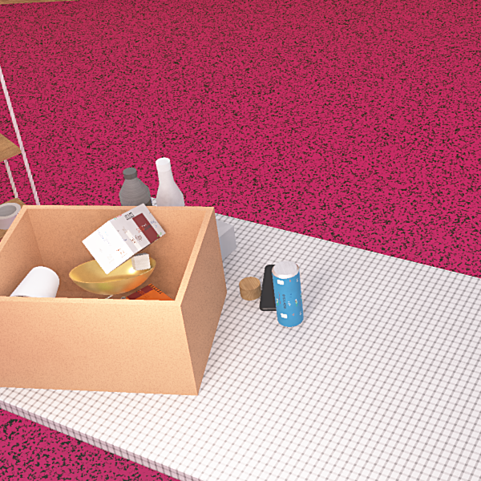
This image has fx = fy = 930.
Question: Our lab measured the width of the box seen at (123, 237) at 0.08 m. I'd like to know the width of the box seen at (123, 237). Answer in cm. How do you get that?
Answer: Actual size ≈ 8.0 cm (from the question)
Answer: 8.0 cm
